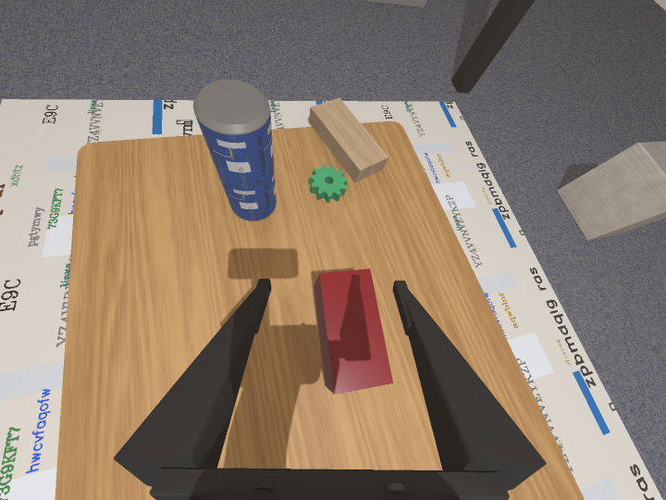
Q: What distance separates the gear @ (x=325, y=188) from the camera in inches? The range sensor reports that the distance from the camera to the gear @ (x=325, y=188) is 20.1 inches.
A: 20.1 inches
